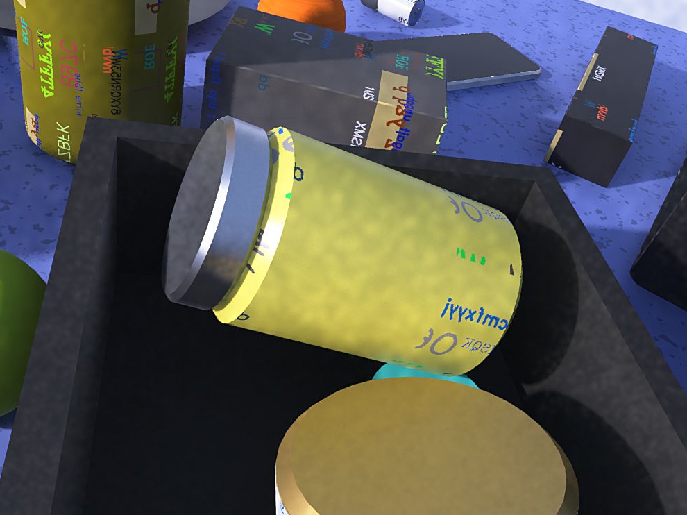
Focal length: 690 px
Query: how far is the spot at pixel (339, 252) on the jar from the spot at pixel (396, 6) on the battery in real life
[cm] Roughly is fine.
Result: Straight line: 43 cm.
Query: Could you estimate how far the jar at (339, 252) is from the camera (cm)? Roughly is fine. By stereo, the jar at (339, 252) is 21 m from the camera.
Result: About 21 cm, going by the photo. Is 21 m a typo?
